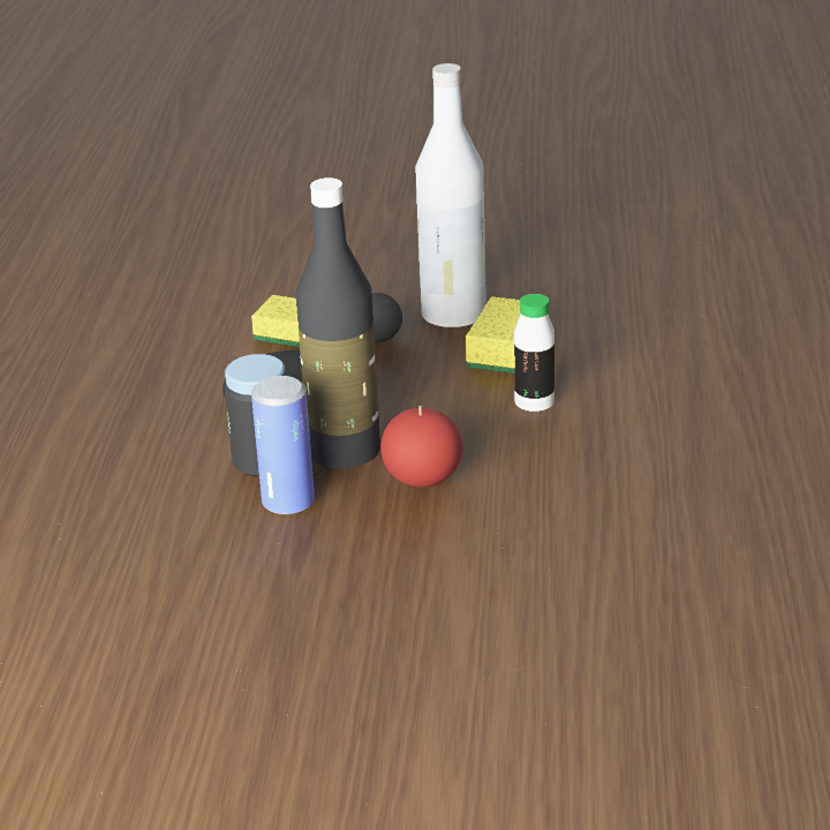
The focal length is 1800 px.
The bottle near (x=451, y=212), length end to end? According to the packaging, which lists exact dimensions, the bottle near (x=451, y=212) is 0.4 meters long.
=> You said it's 0.4 meters.
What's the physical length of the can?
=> 0.2 meters end to end.
